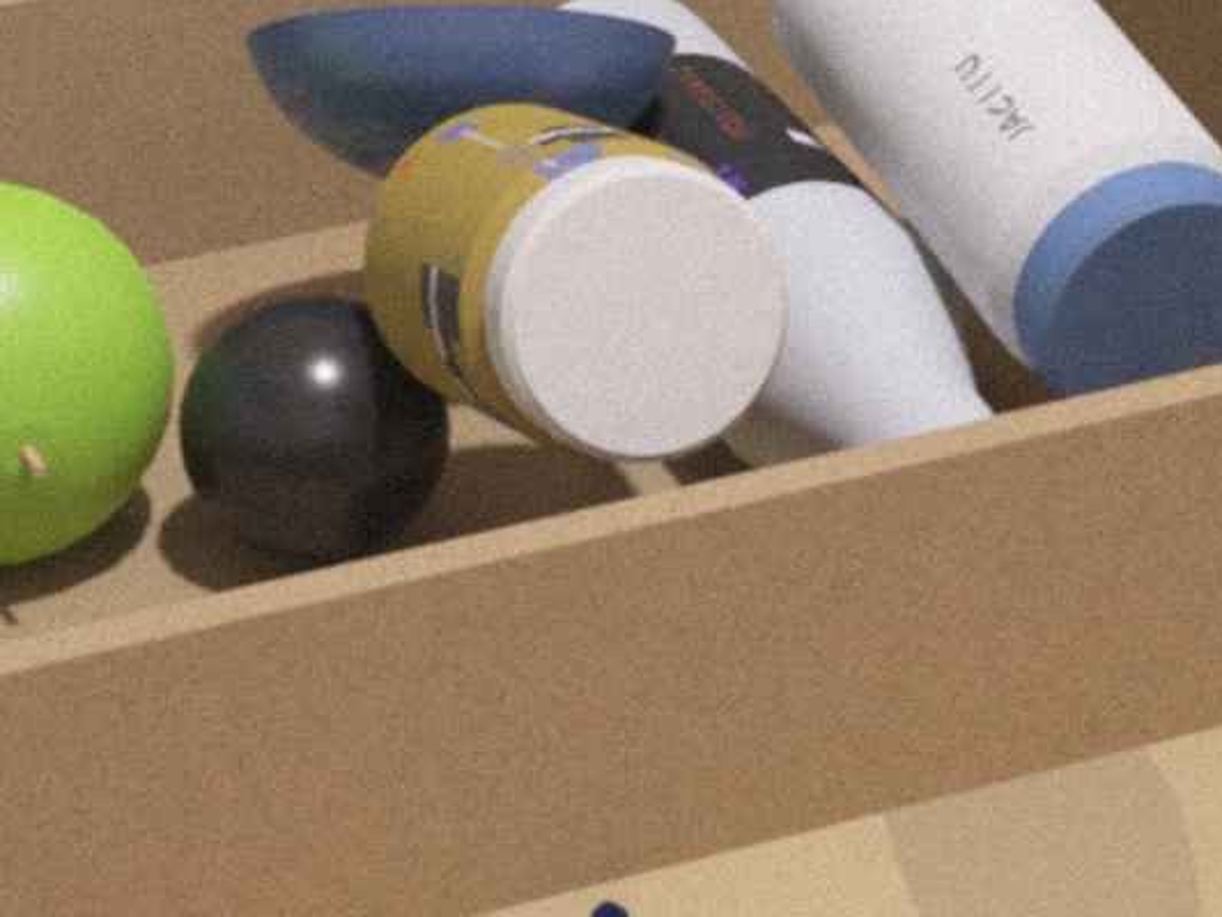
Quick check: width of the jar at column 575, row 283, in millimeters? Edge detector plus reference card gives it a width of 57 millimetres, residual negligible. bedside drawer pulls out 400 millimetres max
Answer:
57 millimetres.
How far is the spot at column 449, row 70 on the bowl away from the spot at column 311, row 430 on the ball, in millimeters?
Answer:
79 millimetres.
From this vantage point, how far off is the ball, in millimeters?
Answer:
1019 millimetres.
